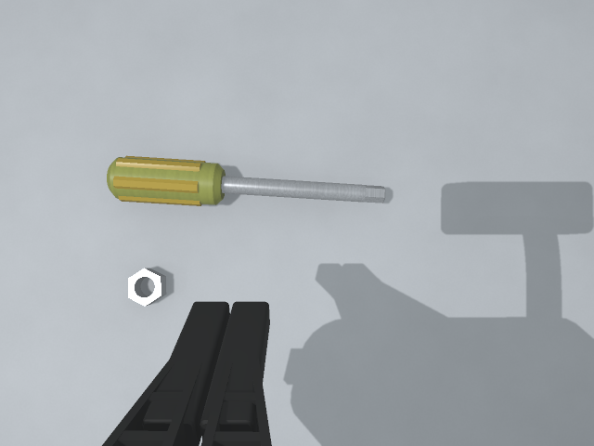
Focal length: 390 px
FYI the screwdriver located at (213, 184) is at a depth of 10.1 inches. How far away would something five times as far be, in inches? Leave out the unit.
50.5
